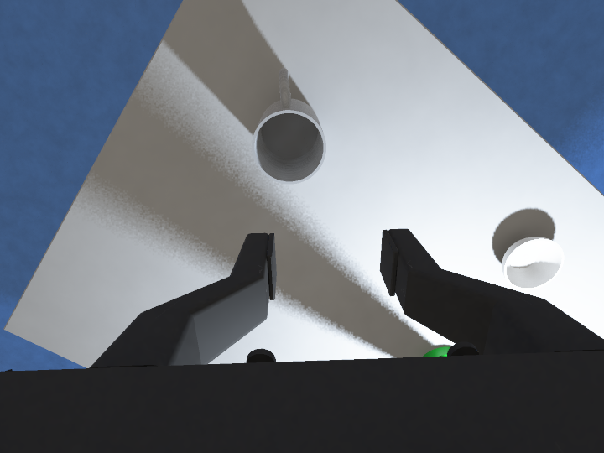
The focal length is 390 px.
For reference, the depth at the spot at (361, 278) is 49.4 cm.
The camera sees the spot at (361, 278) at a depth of 49.4 cm.
